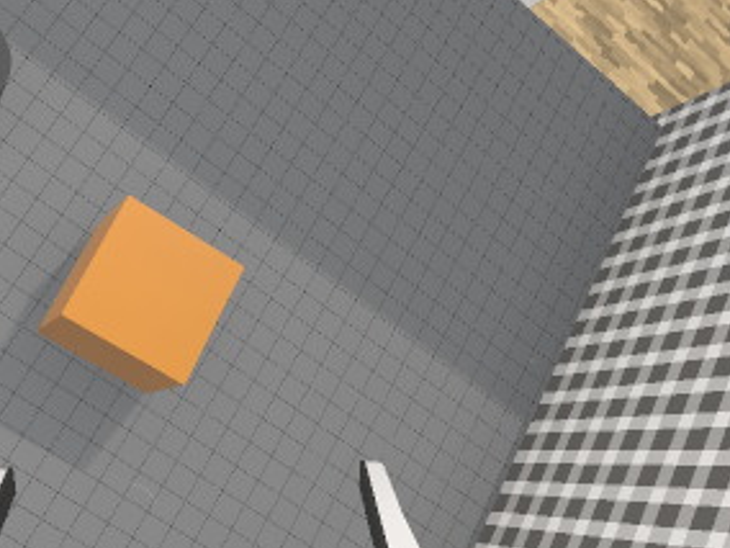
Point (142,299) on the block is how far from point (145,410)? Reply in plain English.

approx 5.3 cm

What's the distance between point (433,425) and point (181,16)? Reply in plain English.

Straight line: 17.6 cm.

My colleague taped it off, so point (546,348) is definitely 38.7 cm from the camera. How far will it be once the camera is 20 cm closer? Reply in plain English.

It works out to 18.7 cm.

